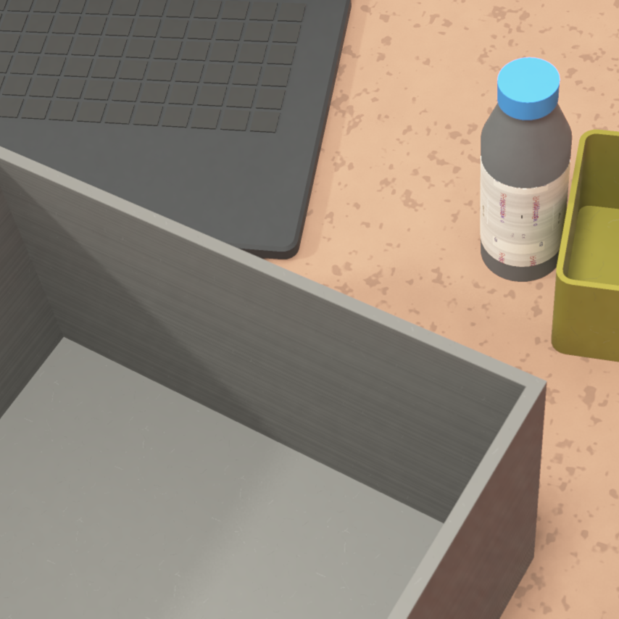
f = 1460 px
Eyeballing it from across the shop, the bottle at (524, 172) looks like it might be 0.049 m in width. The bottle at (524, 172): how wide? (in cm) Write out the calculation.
Depth ≈ 75.9 cm
Opposite edges: (480, 169), (569, 169)
Span in the image = 569 − 480 = 89 px
True span = depth × span in the image ÷ focal length = 75.9 × 89 ÷ 1460 = 4.6 cm
